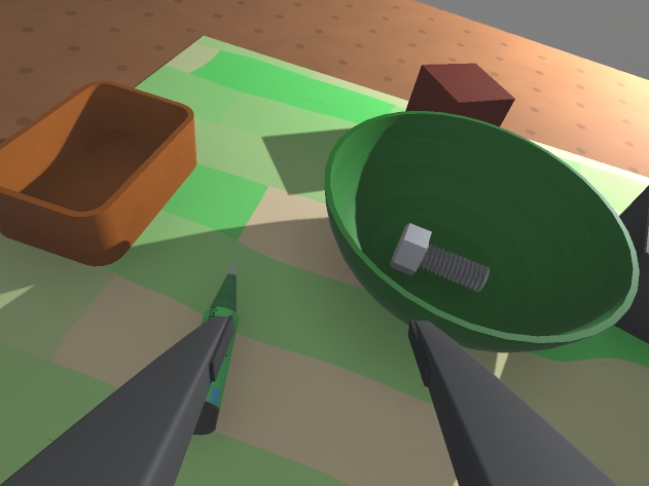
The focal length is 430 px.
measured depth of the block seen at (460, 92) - 12 inches
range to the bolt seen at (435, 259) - 10 inches
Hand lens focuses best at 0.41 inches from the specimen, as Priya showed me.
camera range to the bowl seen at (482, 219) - 11 inches
